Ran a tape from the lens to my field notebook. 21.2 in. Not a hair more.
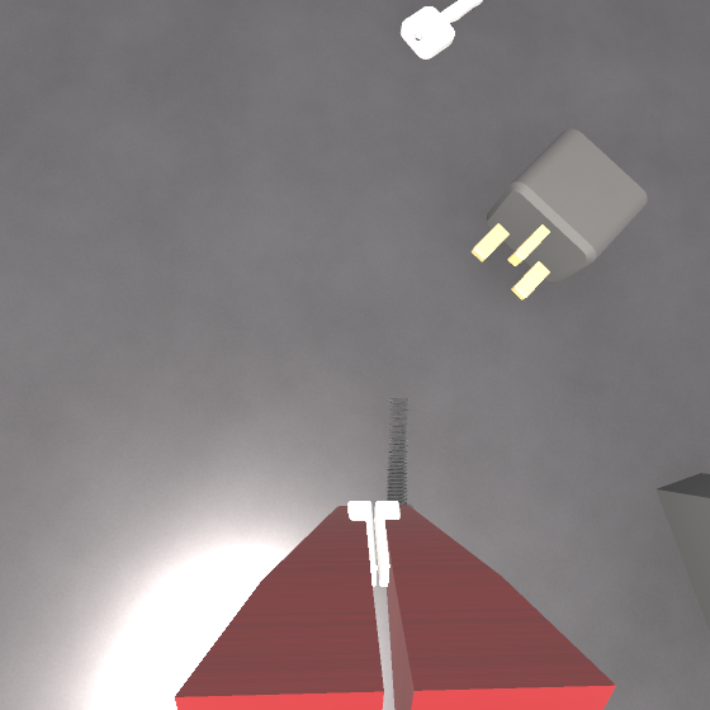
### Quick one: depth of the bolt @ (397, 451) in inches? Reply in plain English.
Approximately 7.1 in.

